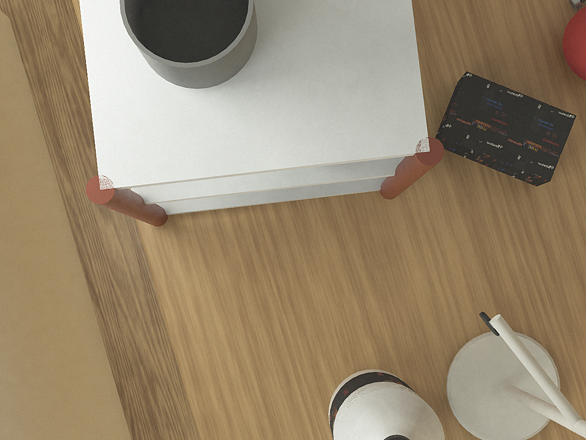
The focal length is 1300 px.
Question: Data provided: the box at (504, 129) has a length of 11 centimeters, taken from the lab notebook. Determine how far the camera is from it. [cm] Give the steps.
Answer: True size ≈ 11.0 cm (your figure)
Opposite edges: (447, 107), (561, 153)
Apparent size = √((561 - 447)² + (153 - 107)²) = 123 px
Depth = focal length × true size / apparent size = 1300 × 11.0 / 123 = 116.3 cm
